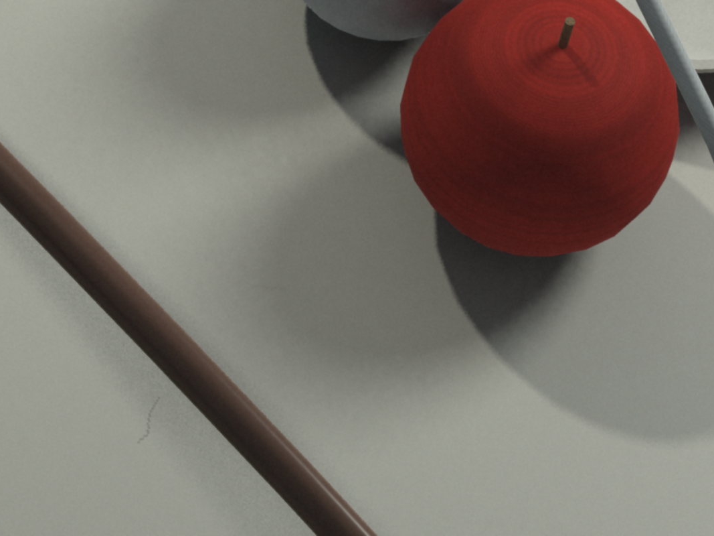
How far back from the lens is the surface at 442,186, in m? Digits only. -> 0.854
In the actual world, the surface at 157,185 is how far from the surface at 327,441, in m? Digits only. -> 0.085
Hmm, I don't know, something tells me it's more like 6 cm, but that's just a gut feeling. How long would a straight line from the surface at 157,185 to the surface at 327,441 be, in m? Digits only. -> 0.085
